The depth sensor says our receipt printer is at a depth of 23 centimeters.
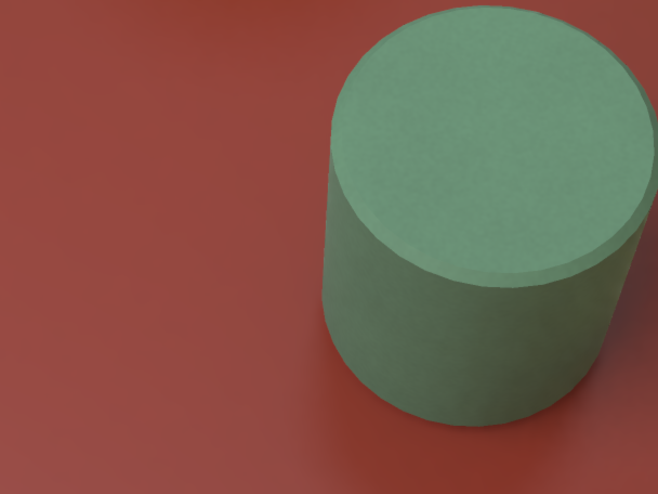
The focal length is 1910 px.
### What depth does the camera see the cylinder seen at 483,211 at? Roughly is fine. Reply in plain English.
The depth of the cylinder seen at 483,211 is 21 centimeters.

